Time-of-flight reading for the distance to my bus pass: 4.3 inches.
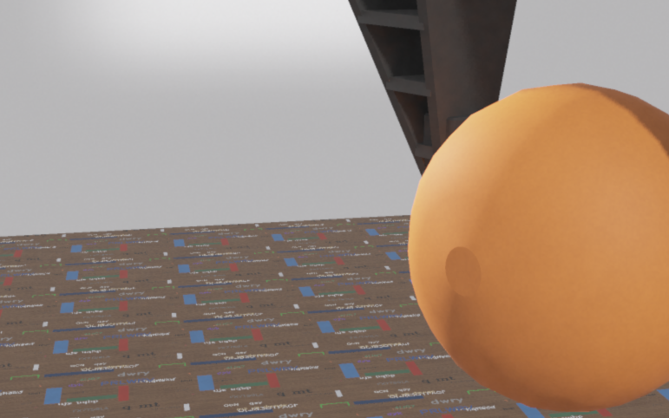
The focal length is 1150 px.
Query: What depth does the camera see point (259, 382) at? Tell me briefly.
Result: Point (259, 382) sits about 111.8 inches away.
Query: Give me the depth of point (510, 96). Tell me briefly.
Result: Somewhere near 8.2 inches.
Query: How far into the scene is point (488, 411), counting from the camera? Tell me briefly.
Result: 103.5 inches or so.
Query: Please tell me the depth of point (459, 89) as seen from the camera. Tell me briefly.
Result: 9.2 inches, roughly.
